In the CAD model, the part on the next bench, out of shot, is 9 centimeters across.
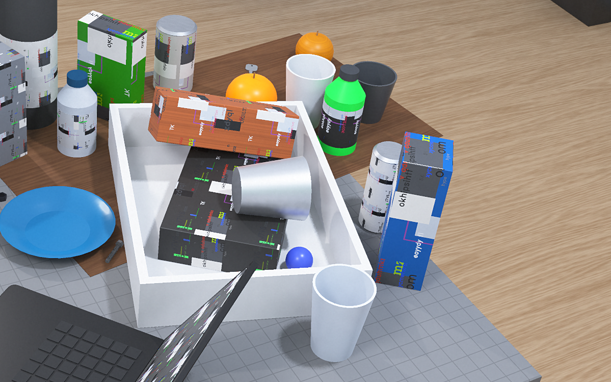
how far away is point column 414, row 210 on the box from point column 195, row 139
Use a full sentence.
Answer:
Measured point to point, point column 414, row 210 on the box and point column 195, row 139 are 34 centimeters apart.
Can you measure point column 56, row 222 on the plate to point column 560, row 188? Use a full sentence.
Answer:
From point column 56, row 222 on the plate to point column 560, row 188 it is 220 centimeters.
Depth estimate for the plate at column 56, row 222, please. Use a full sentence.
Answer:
The depth at the plate at column 56, row 222 is 148 centimeters.
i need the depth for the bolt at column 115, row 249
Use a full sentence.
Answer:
The range from the camera to the bolt at column 115, row 249 is 145 centimeters.
